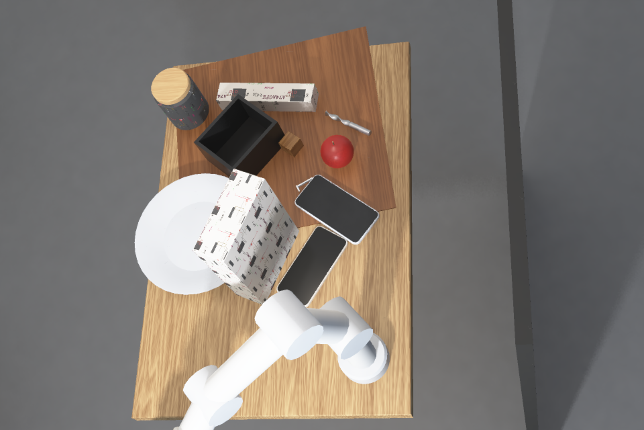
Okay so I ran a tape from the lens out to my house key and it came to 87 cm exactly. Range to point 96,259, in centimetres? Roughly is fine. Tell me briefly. In camera coordinates, point 96,259 has a depth of 252 cm.
